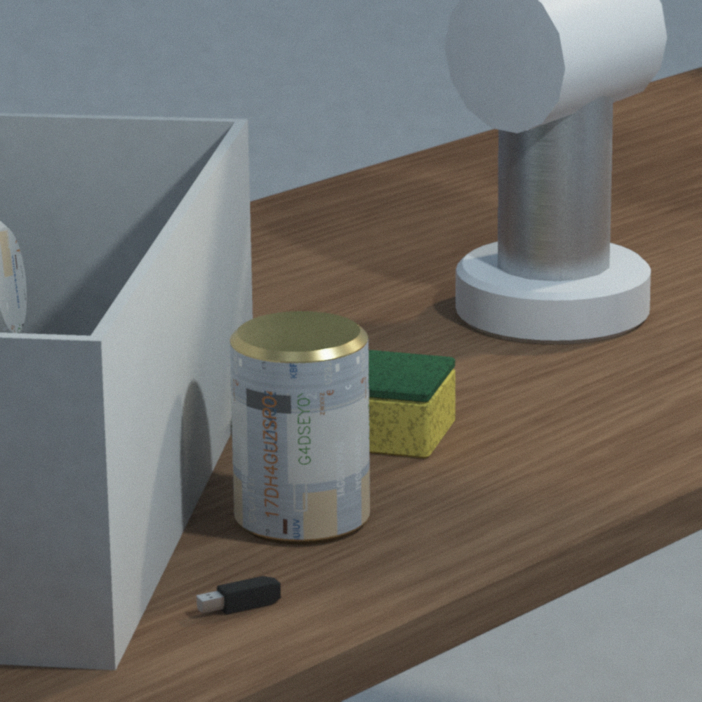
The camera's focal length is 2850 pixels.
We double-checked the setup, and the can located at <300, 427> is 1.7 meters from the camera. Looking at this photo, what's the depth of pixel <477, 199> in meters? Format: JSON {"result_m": 2.4}
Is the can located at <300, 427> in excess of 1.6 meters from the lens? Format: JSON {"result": true}
